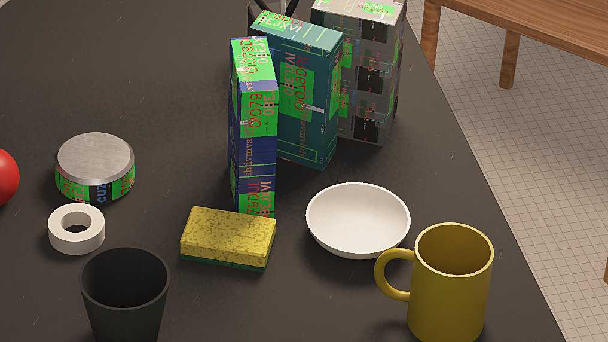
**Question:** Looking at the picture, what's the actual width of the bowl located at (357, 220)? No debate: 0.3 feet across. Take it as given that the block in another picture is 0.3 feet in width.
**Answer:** 0.3 feet

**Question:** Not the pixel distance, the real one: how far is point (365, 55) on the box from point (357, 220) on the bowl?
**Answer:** Approximately 0.5 feet

